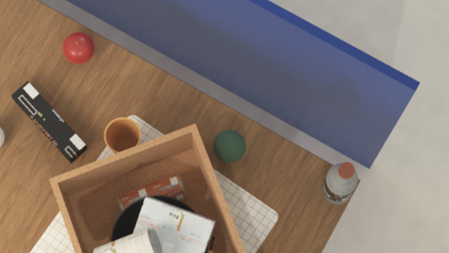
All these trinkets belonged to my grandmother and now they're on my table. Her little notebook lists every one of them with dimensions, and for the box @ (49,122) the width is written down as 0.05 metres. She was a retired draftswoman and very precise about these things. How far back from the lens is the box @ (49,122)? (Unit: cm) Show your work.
Physical span ≈ 5.0 cm (as stated)
Edges: (41, 129), (58, 114)
Apparent span = √((58 − 41)² + (129 − 114)²) = 23 px
Focal length ≈ 1390 px
Distance from the camera = focal length × physical span / apparent span = 1390 × 5.0 / 23 = 302.2 cm
